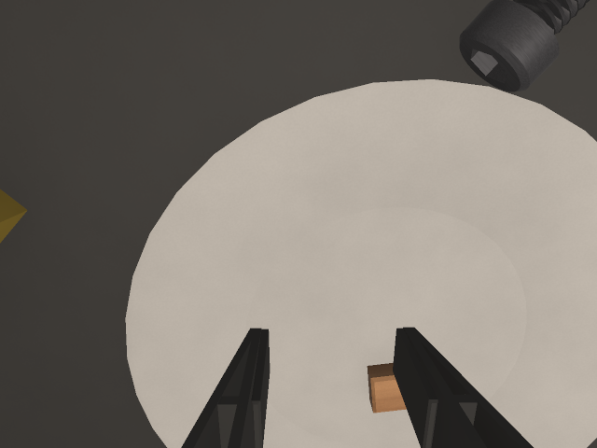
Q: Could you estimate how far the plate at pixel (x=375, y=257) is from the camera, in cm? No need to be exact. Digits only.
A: 17
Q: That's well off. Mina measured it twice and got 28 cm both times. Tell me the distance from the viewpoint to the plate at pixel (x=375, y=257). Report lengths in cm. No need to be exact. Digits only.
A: 28
